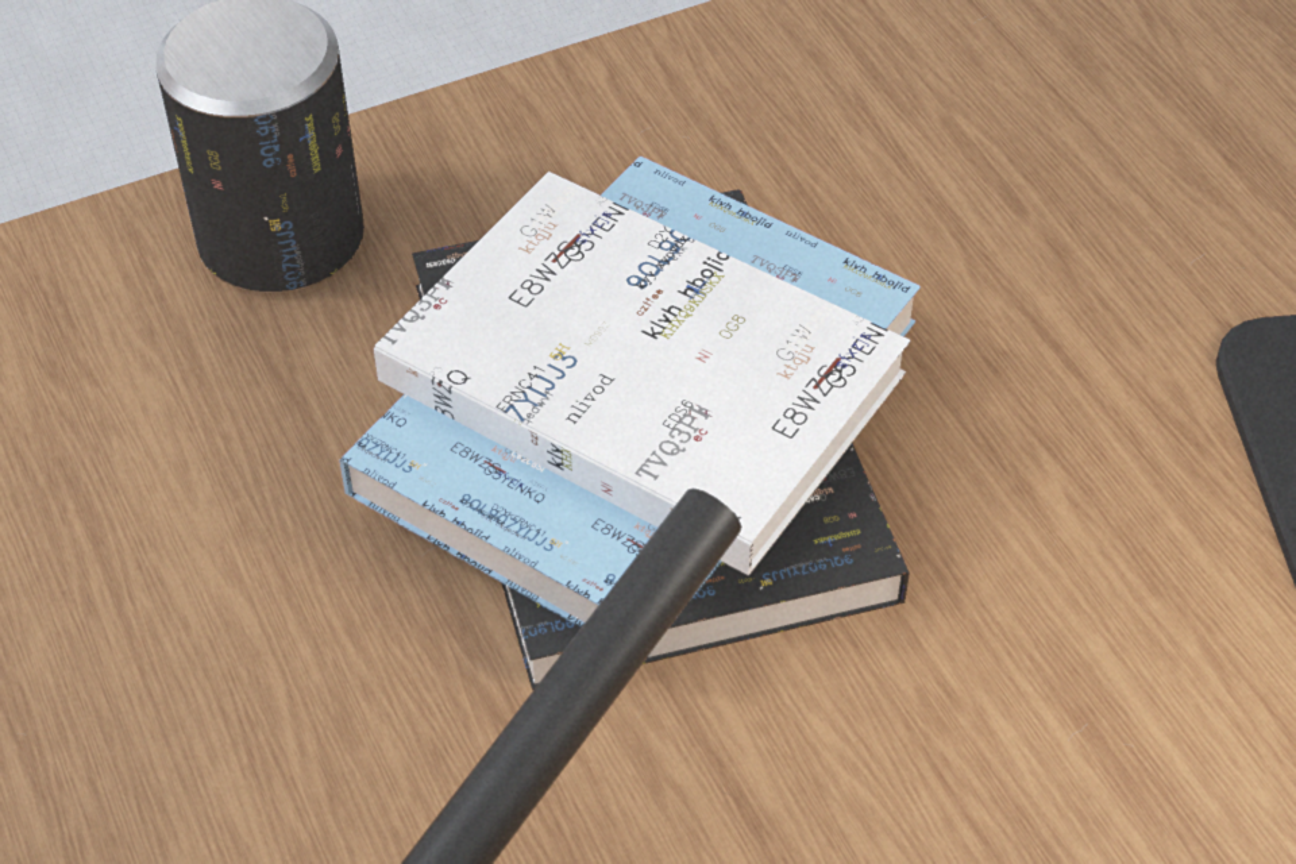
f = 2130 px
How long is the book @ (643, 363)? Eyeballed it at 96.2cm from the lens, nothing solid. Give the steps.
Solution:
Depth ≈ 83.2 cm
Edge pixels: (457, 262), (836, 461)
Apparent size = √((836 - 457)² + (461 - 262)²) = 428 px
Real size = depth · apparent size / focal length = 83.2 · 428 / 2130 = 16.7 cm
